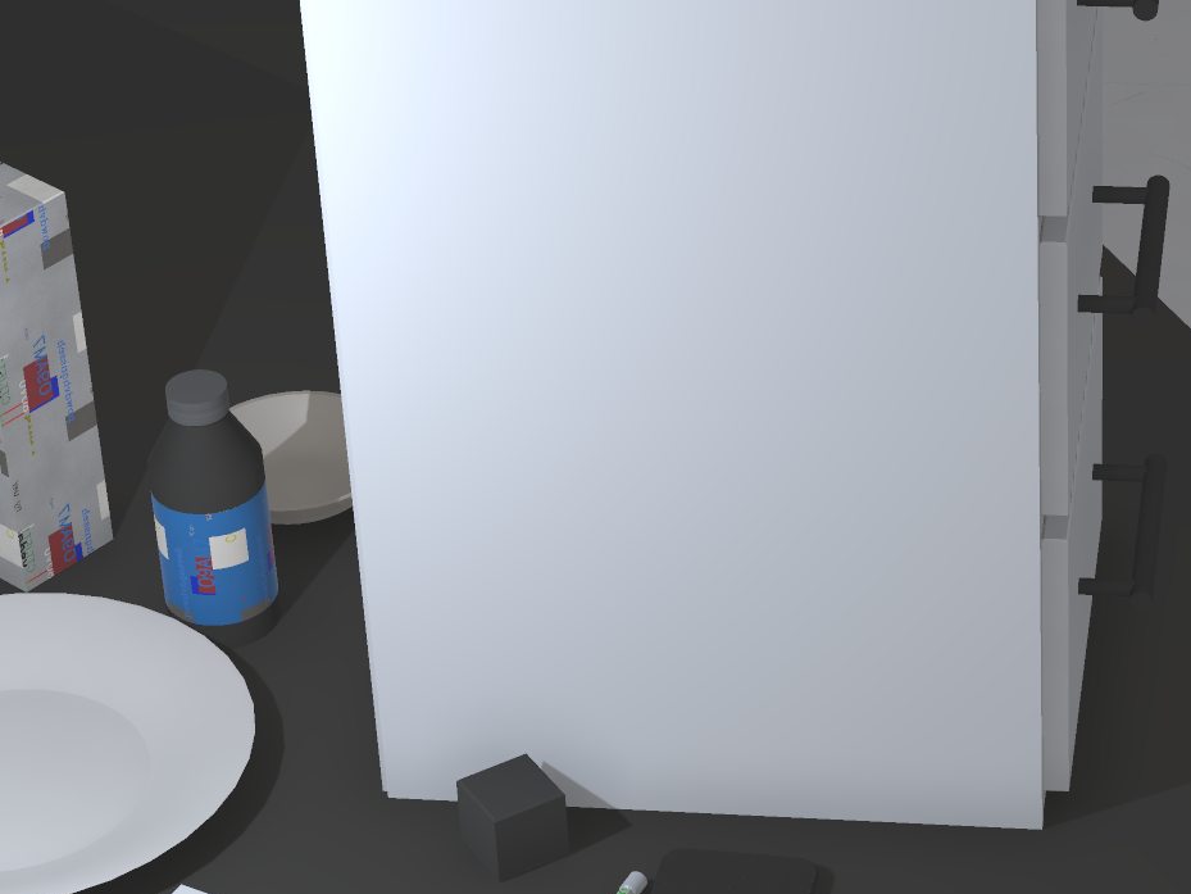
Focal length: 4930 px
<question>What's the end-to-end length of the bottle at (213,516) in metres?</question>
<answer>0.15 meters</answer>
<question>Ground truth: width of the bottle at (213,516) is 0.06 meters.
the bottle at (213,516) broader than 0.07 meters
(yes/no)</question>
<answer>no</answer>
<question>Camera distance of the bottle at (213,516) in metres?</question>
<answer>2.59 meters</answer>
